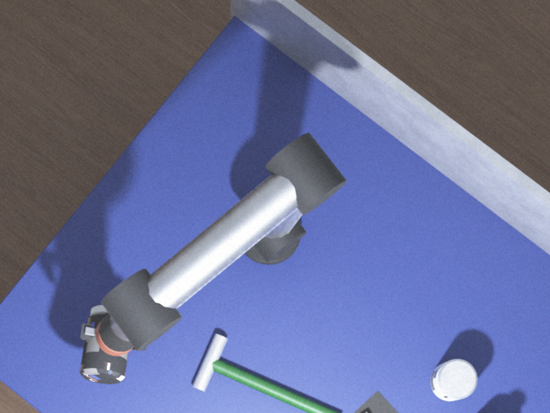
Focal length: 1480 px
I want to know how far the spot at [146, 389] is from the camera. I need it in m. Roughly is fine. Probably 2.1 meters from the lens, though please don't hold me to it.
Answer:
2.9
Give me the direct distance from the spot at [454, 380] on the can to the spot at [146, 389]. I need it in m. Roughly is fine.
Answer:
0.6
